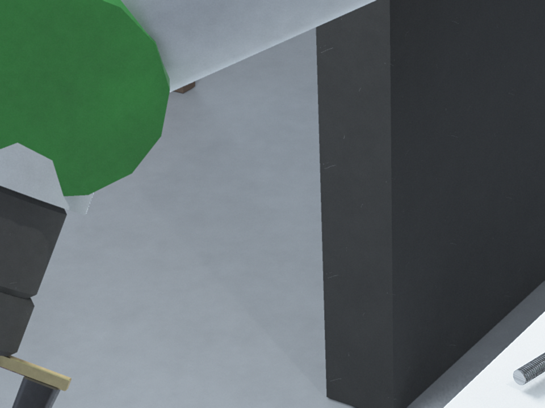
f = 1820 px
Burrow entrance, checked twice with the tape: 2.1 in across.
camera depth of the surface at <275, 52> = 151.1 in
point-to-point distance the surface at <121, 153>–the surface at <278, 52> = 118.9 in
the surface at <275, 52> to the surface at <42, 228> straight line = 118.5 in
